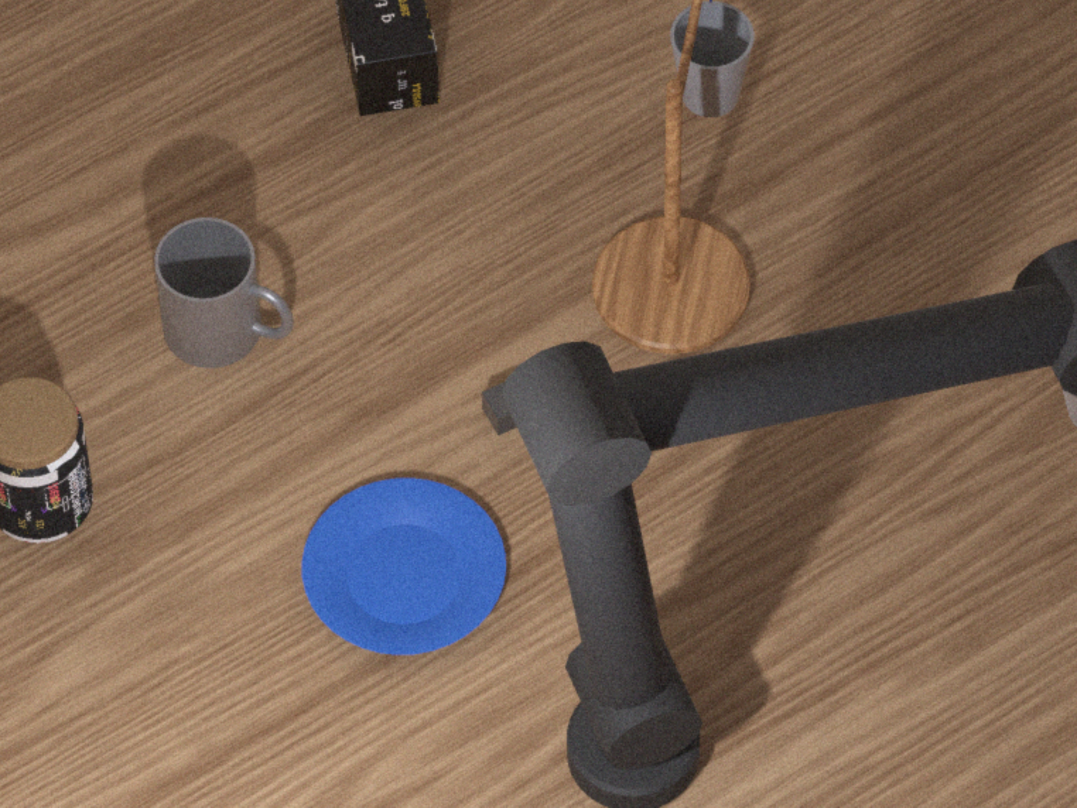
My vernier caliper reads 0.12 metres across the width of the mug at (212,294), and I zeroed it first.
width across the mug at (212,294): 0.12 metres
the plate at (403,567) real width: 0.22 metres
